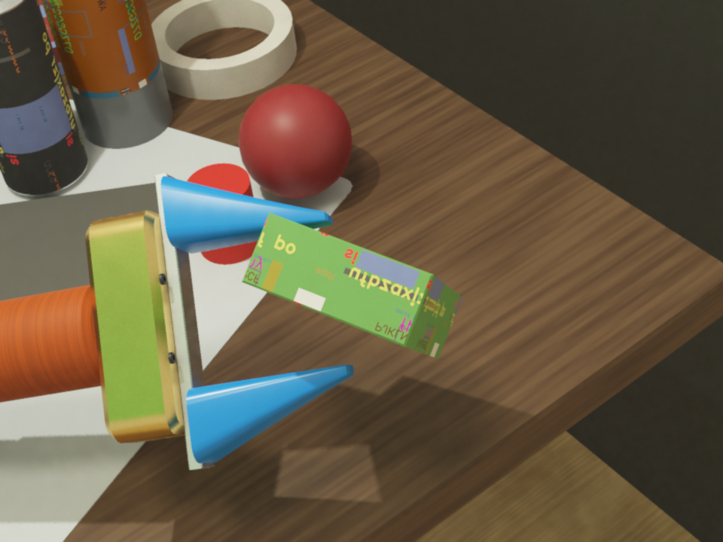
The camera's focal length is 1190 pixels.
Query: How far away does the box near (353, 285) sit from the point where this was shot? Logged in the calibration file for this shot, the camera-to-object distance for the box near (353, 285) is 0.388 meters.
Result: 0.388 meters
